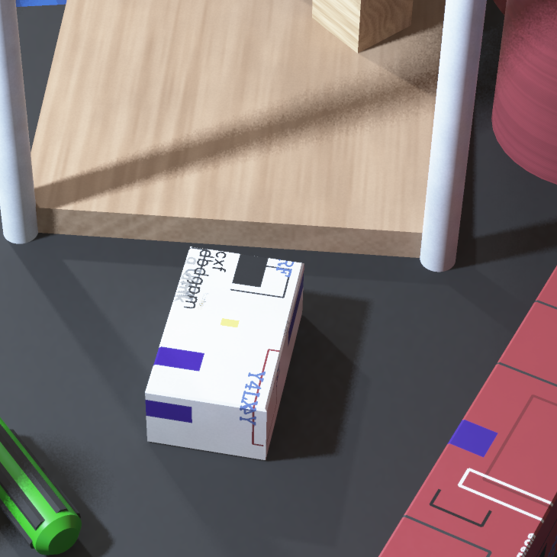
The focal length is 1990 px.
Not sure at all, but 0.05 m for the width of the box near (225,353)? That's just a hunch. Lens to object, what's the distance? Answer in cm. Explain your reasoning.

True size ≈ 4.5 cm
Edge pixels: (162, 336), (288, 367)
Size in pixels = √((288 - 162)² + (367 - 336)²) = 130 px
Depth = focal length · true size / size in pixels = 1990 · 4.5 / 130 = 68.9 cm
